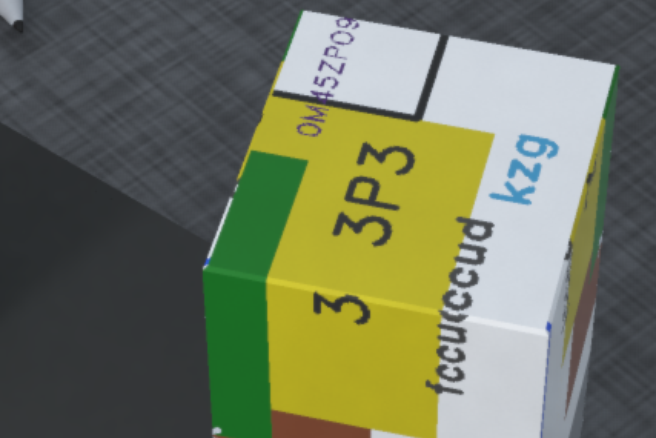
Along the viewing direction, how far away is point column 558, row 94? 558 millimeters
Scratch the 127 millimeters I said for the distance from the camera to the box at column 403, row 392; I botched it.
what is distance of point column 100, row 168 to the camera 1111 millimeters
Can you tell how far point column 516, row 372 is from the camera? 527 millimeters
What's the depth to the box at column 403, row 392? 541 millimeters
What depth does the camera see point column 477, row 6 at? 1172 millimeters
